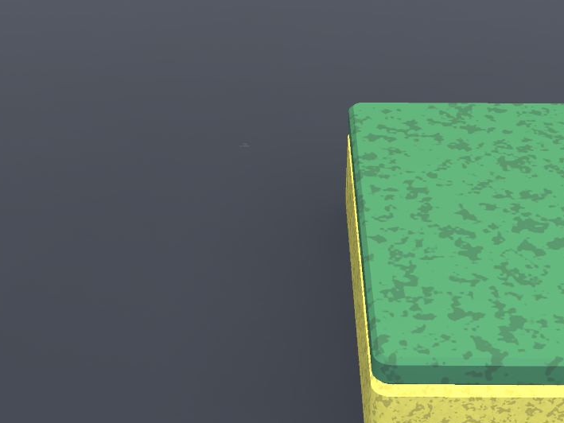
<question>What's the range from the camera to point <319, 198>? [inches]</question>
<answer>13.9 inches</answer>
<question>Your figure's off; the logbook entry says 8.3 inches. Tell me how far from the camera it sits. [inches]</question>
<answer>8.3 inches</answer>
